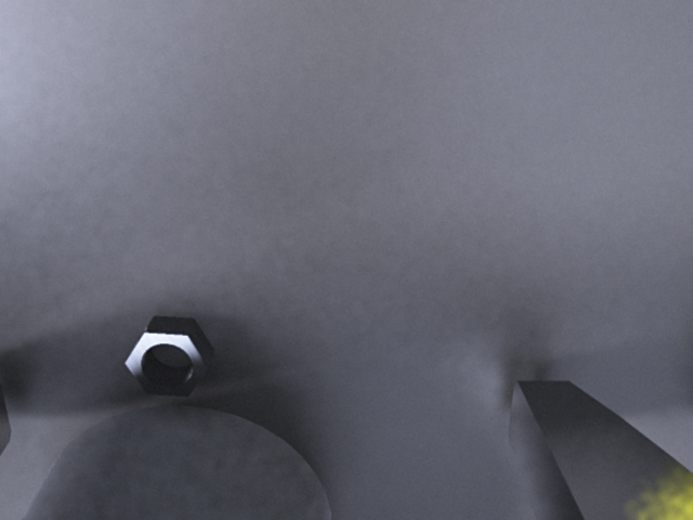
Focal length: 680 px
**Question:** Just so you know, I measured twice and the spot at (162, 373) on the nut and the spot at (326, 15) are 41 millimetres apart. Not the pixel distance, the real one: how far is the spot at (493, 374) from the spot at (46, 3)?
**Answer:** 59 millimetres

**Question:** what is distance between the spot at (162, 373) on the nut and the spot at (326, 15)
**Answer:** 41 millimetres

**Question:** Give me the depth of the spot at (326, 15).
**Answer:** 61 millimetres

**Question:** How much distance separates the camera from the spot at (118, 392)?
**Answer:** 77 millimetres

